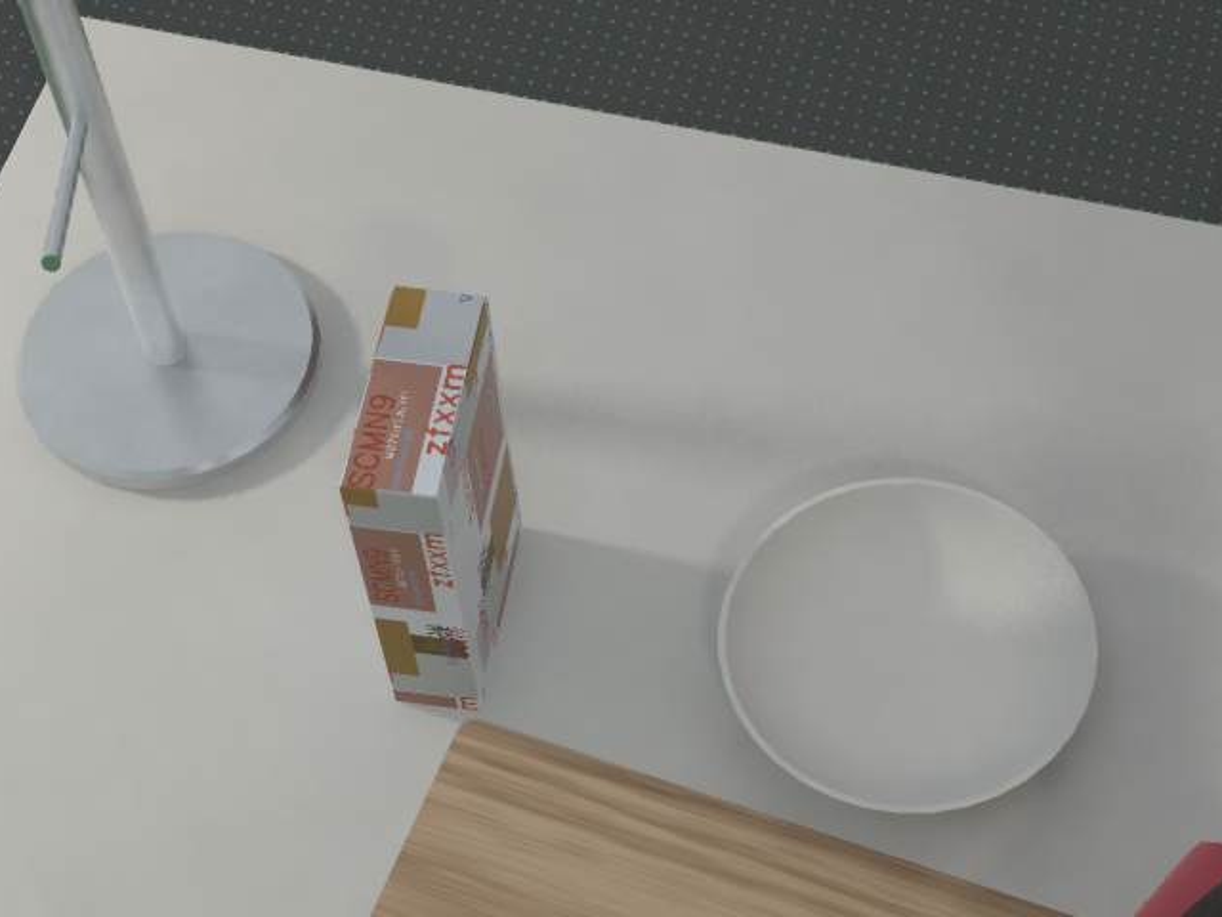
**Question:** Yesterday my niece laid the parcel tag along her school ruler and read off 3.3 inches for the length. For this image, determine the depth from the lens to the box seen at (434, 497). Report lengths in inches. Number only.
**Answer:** 36.4

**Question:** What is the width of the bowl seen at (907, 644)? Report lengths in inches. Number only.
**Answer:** 6.2

